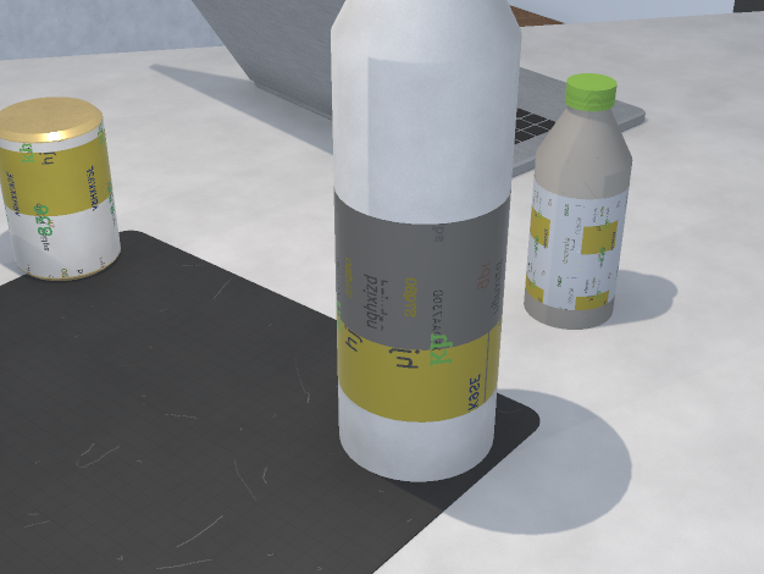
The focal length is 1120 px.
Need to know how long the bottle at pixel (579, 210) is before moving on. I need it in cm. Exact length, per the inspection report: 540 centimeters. About 16.4 centimeters, going by the photo. Is 540 centimeters a typo?
